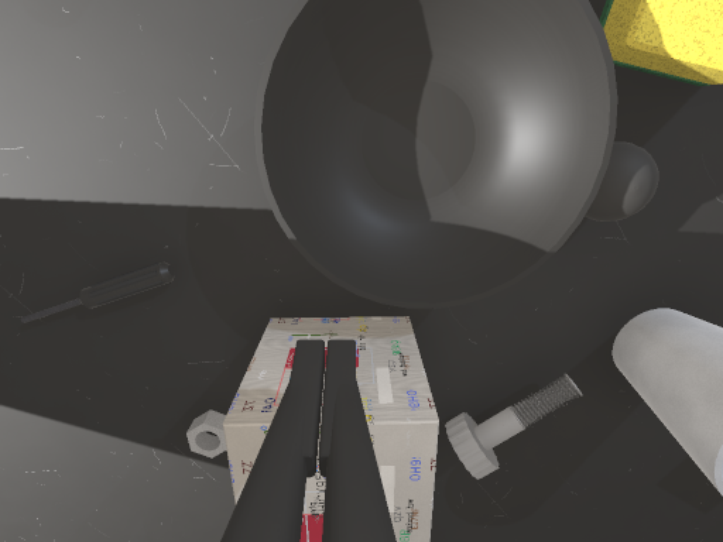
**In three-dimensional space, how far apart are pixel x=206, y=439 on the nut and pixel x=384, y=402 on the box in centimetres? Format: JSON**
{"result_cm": 16.8}

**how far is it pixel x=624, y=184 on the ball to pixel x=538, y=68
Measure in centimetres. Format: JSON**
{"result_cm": 6.7}

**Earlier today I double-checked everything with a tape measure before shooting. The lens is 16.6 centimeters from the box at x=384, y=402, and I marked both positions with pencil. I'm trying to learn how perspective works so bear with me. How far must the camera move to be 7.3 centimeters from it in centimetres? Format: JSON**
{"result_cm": 9.3}

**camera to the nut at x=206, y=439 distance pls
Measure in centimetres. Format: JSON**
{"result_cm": 26.9}

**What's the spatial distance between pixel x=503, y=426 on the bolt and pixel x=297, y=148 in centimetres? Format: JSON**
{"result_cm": 20.6}

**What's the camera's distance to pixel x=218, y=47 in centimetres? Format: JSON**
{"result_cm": 19.3}

